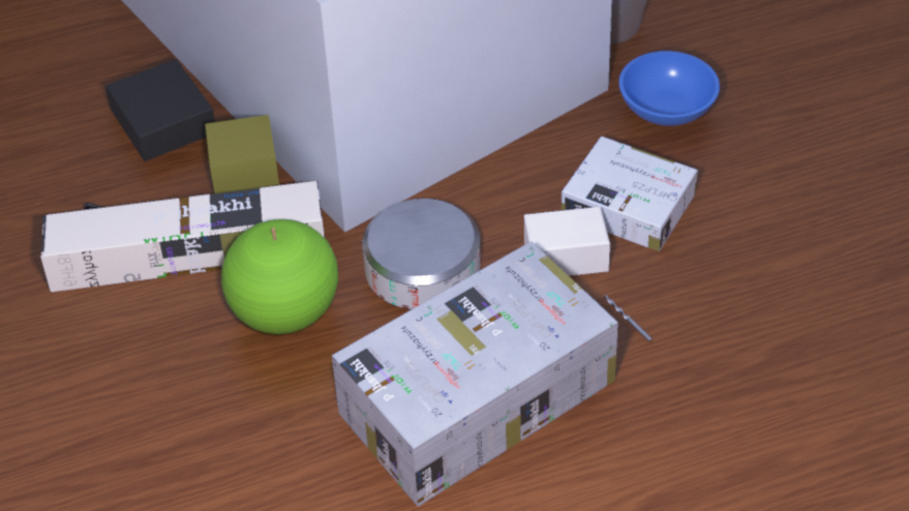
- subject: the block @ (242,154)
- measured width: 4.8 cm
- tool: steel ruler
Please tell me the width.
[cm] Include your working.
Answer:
Physical size = 4.8 cm (as stated)
No estimate is needed, so the answer is 4.8 cm.
